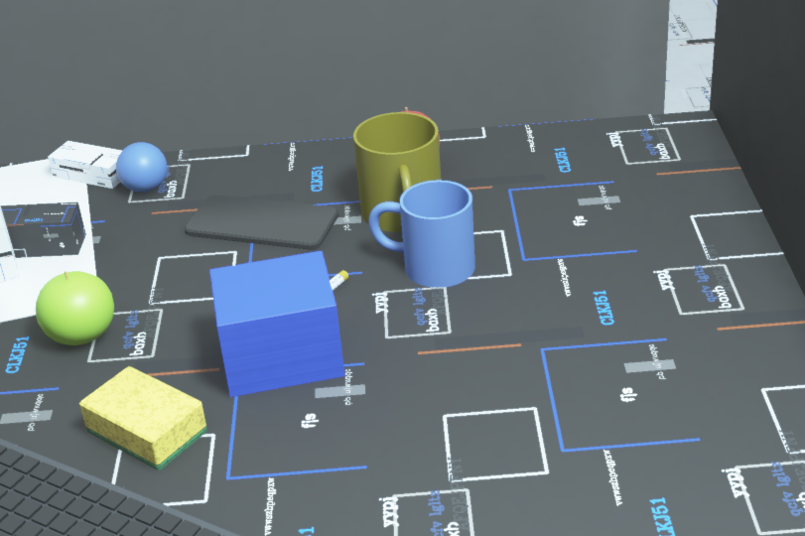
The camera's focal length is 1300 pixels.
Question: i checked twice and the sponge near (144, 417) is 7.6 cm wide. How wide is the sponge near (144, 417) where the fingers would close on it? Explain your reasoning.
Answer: Physical size ≈ 7.6 cm, as given
There's nothing to calculate: the width is 7.6 cm.
